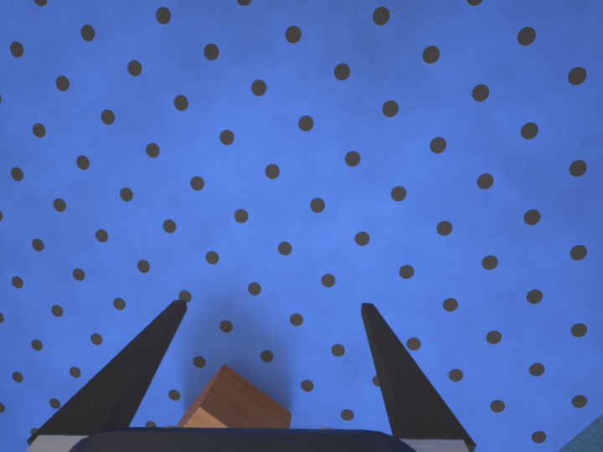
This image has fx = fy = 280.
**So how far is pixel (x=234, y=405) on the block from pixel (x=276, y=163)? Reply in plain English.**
It comes to 14.6 cm.

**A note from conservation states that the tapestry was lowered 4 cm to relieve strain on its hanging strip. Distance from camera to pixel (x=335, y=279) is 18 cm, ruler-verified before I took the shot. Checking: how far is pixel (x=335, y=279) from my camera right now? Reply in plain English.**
18 cm from the camera.

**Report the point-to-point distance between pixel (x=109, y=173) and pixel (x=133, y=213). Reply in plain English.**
I get 2.9 cm.

